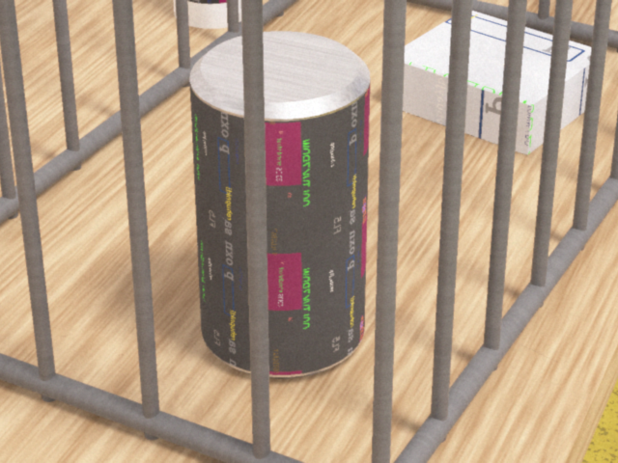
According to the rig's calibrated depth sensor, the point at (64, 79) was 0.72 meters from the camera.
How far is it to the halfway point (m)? 0.36
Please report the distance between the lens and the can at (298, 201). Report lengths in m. 0.564
